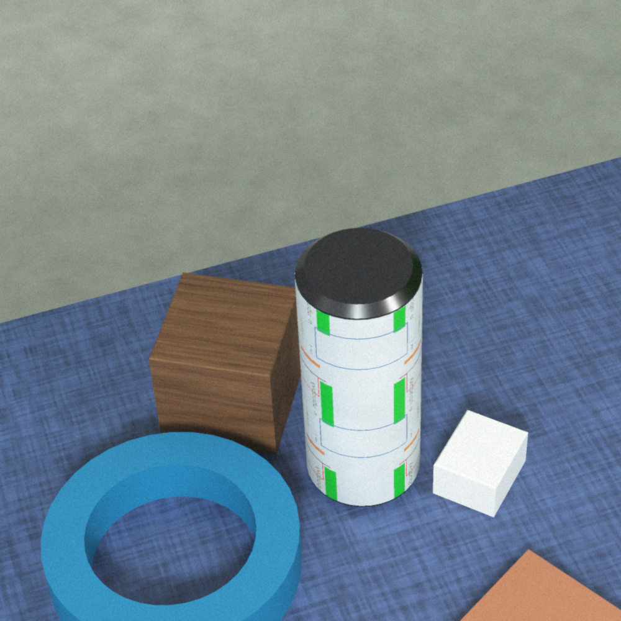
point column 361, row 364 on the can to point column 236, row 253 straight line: 60 inches
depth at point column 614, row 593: 28.4 inches
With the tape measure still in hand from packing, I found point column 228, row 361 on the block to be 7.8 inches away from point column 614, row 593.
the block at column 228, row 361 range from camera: 29.1 inches
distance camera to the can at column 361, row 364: 26.6 inches
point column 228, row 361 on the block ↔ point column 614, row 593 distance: 7.8 inches
